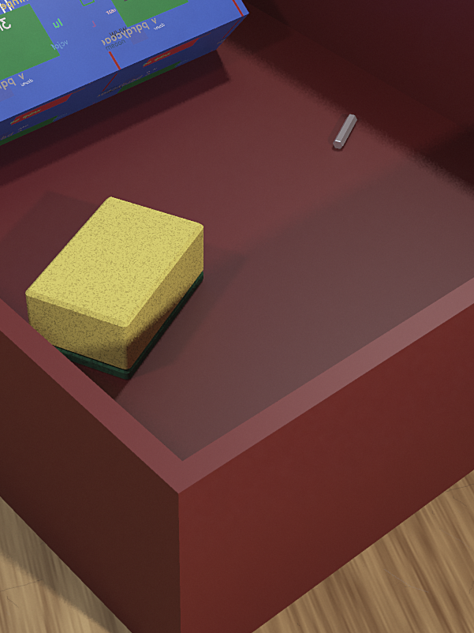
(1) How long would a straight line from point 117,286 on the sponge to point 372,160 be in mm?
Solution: Roughly 221 mm.
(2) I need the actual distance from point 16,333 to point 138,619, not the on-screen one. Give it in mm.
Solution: About 131 mm.
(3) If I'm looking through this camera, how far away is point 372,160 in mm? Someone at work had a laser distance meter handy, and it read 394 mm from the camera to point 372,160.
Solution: According to the information above, 394 mm.
